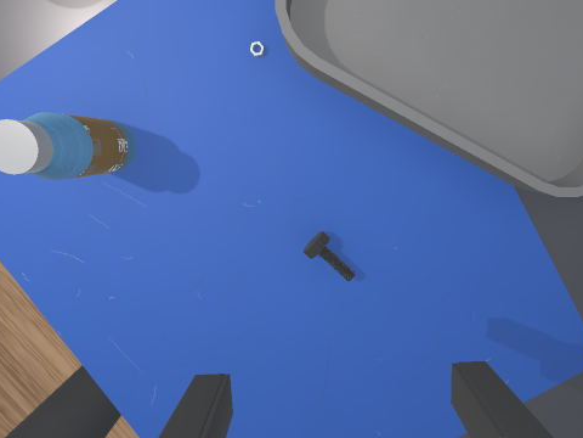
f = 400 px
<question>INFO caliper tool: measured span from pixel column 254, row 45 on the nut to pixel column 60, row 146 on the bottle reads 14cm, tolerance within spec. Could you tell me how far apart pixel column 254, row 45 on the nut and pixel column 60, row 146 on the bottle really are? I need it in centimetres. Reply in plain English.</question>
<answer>It comes to 14cm.</answer>
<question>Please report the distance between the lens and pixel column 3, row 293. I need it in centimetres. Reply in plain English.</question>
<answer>That's 98.4cm.</answer>
